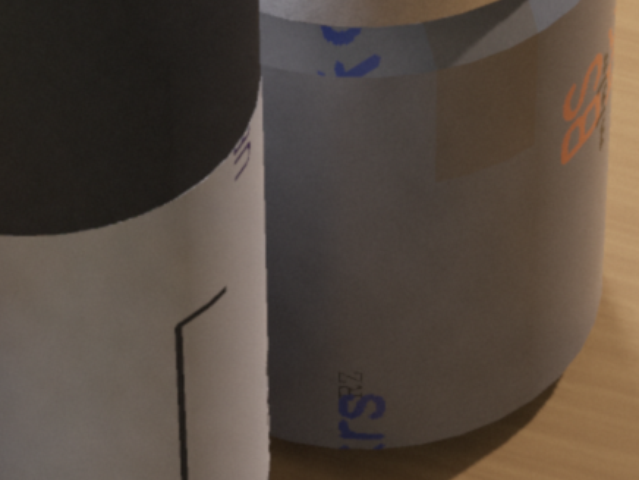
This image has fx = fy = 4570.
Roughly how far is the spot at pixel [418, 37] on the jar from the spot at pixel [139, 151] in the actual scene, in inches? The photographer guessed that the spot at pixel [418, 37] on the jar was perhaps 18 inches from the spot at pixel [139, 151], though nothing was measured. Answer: Around 3.3 inches, point to point.
